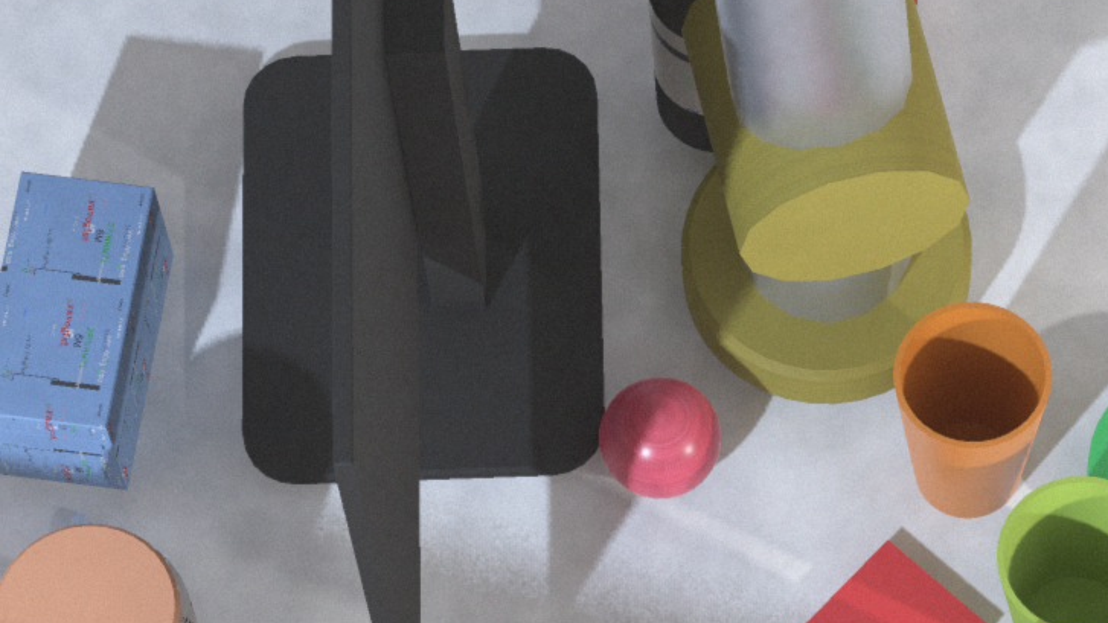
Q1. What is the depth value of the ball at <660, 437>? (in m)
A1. 2.41 meters from the camera.

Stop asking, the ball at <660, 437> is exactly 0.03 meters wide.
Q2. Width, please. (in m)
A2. 0.03 meters wide.

